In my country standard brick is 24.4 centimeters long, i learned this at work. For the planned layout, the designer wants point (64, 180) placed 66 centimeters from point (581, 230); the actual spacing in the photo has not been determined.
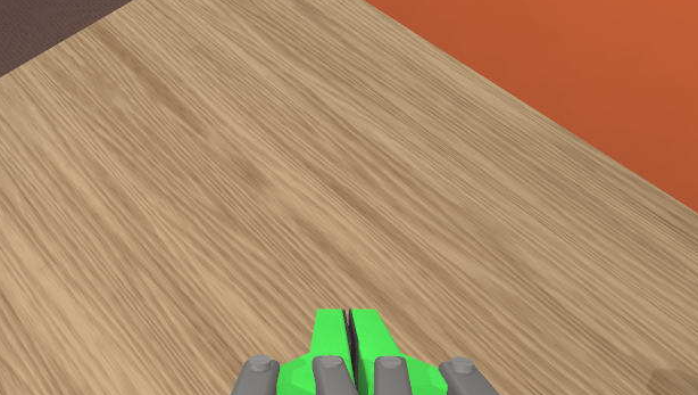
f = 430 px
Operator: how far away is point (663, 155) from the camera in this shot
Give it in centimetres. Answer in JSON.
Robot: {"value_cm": 57.1}
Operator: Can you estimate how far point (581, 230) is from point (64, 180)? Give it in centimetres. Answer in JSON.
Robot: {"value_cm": 53.6}
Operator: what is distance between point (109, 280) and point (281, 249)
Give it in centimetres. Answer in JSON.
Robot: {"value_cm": 16.6}
